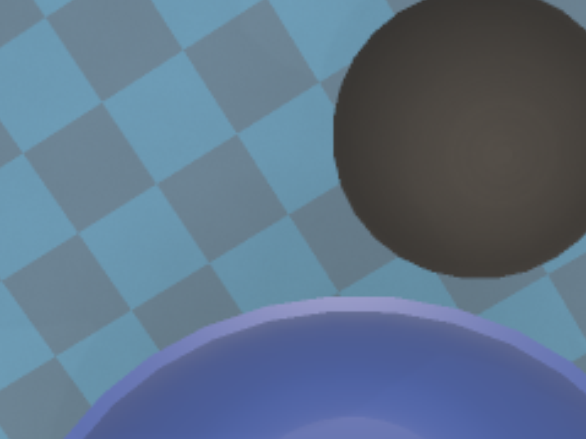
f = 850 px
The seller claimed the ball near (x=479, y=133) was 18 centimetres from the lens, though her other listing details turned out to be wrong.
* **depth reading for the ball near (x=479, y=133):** 13.9 centimetres.
